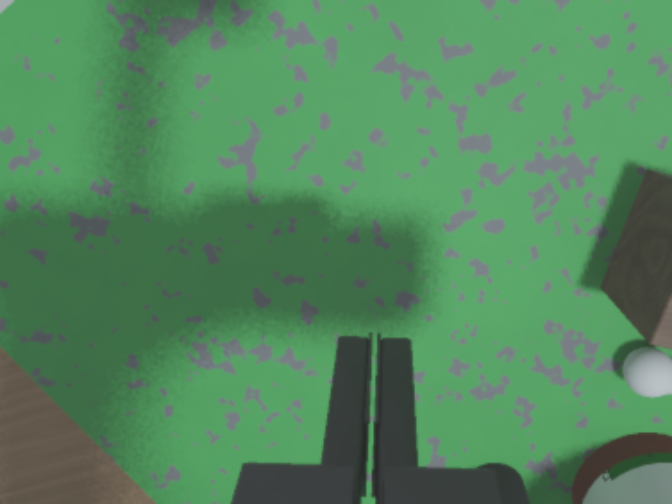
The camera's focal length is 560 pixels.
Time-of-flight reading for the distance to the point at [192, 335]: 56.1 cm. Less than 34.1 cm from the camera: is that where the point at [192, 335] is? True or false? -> false
